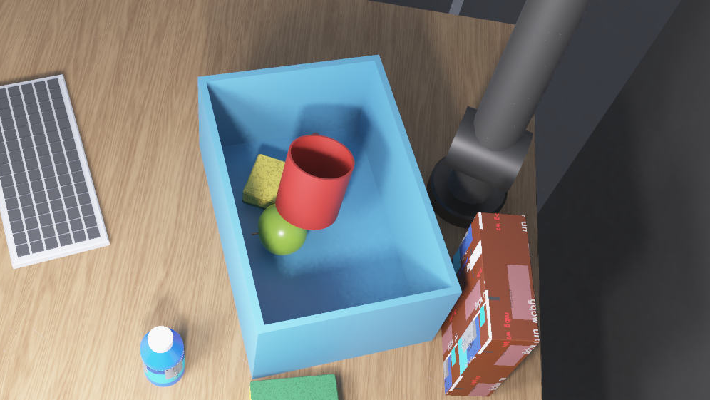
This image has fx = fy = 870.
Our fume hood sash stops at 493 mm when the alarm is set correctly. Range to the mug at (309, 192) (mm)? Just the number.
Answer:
1156
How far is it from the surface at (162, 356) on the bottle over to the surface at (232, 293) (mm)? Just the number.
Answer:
178
